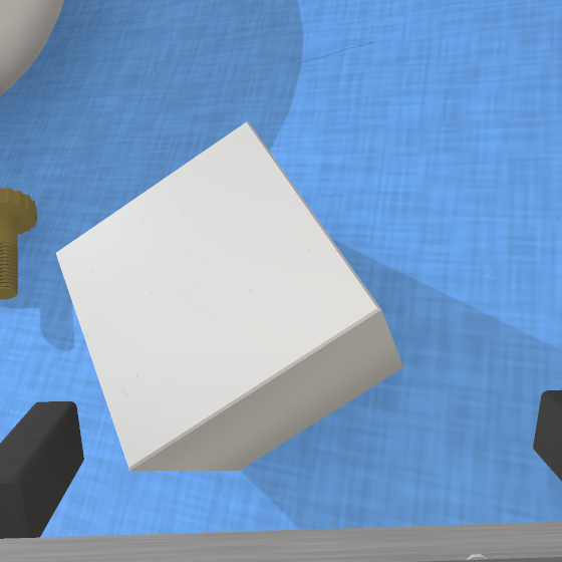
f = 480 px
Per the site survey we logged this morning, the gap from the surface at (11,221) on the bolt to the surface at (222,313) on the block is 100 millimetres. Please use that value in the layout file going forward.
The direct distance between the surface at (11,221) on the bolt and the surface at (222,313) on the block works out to 100 millimetres.
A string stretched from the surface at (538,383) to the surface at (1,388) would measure 132 millimetres.
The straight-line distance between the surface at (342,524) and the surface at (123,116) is 133 millimetres.
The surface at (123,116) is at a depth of 155 millimetres.
